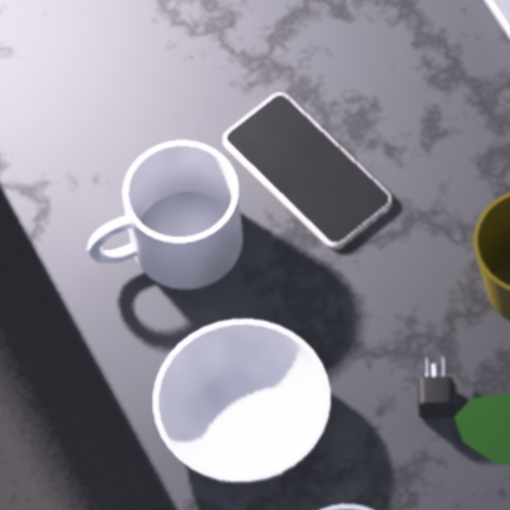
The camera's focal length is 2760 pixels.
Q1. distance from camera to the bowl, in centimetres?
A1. 215 centimetres

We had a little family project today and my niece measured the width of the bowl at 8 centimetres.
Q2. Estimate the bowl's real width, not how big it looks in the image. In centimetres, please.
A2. 8 centimetres

